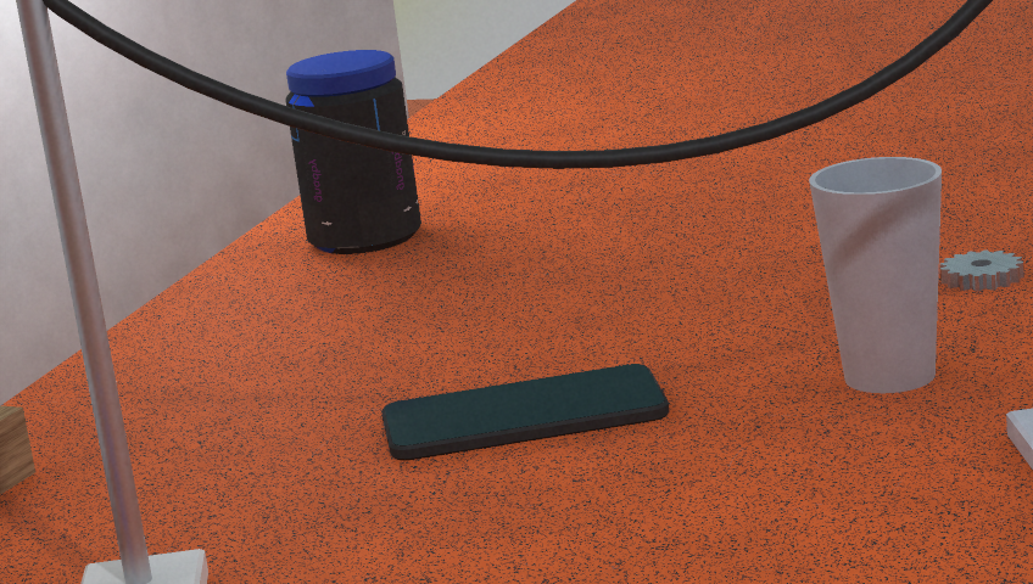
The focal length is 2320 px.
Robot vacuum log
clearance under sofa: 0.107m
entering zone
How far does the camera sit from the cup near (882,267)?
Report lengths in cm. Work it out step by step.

Real size ≈ 12.4 cm
Opposite edges: (875, 157), (875, 392)
Size in the image = 392 - 157 = 235 px
Distance = focal length * real size / size in the image = 2320 * 12.4 / 235 = 122.4 cm
